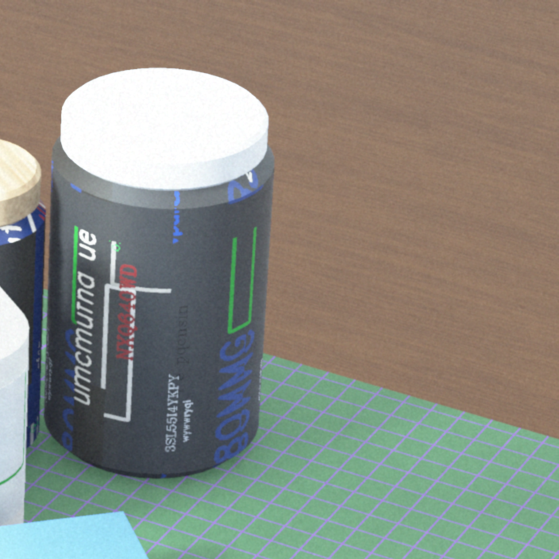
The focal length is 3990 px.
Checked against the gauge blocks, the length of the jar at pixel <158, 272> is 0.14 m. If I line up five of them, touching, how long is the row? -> Going by the figure you gave, it's 0.7 m.
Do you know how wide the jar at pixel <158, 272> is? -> 0.07 m
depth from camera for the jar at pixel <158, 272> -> Depth: 1.33 m.
